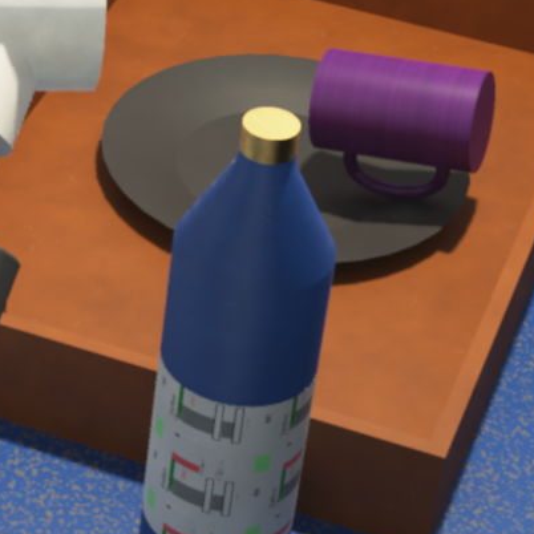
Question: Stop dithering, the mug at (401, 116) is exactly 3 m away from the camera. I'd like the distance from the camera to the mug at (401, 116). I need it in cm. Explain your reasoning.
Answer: Depth ≈ 300.0 cm (as stated)
Answer: 300.0 cm
